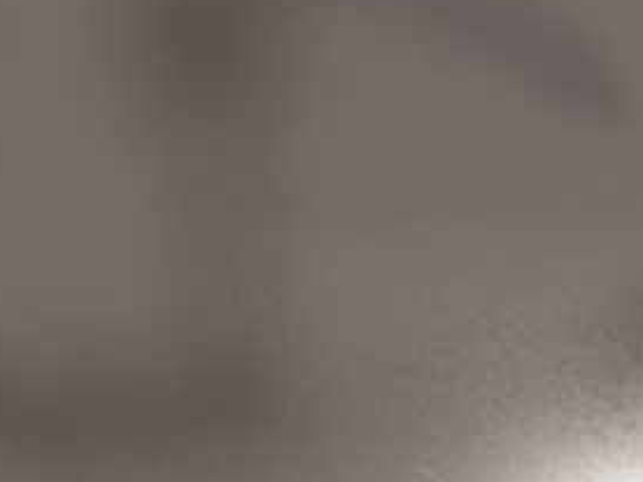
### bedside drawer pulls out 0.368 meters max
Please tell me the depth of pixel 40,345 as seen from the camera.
0.113 meters

